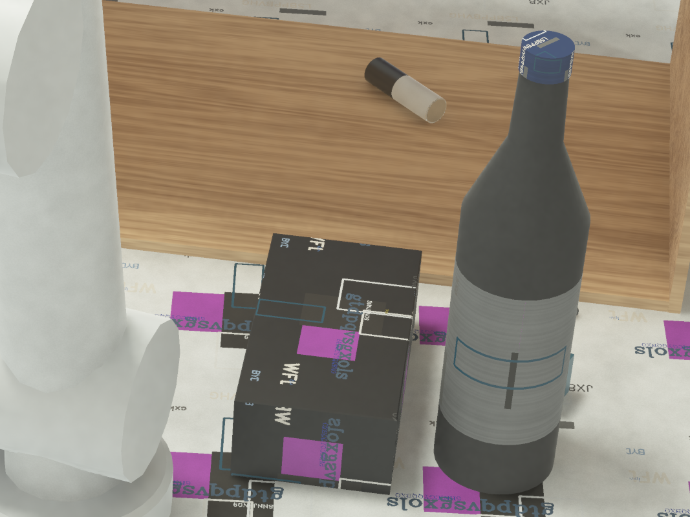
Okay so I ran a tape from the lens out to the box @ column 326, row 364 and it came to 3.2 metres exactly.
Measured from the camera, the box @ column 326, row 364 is 3.2 metres away.
